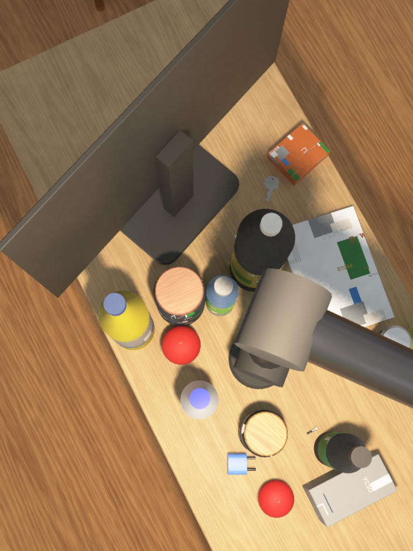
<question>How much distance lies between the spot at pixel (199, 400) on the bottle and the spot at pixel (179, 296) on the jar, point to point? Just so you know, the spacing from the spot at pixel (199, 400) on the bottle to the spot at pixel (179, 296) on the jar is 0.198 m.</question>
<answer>It comes to 0.198 m.</answer>
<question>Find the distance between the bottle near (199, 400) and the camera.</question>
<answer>The camera is 1.014 m from the bottle near (199, 400).</answer>
